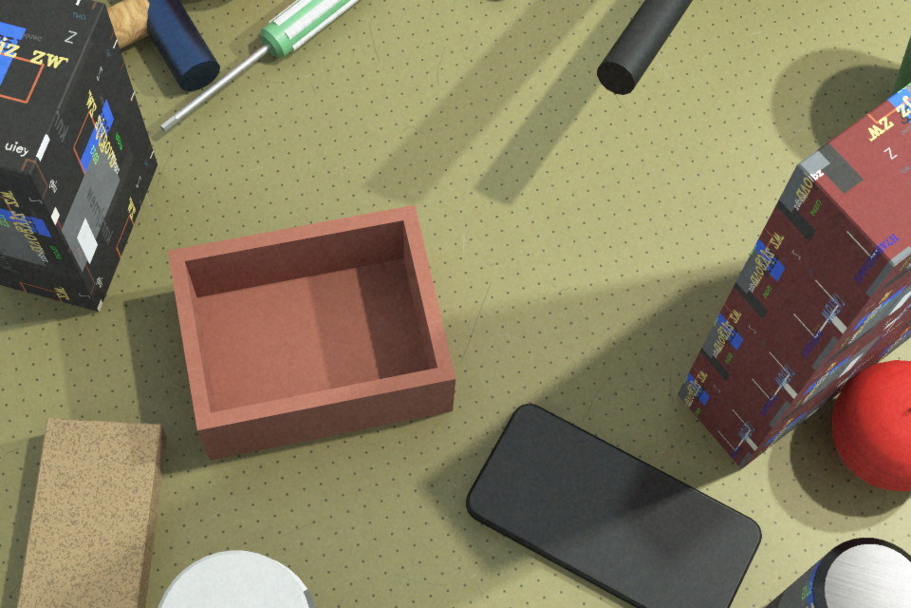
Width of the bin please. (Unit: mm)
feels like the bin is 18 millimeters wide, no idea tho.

about 134 millimeters

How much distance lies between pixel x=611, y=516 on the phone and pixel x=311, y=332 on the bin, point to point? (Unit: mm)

about 195 millimeters

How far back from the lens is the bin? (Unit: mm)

about 837 millimeters

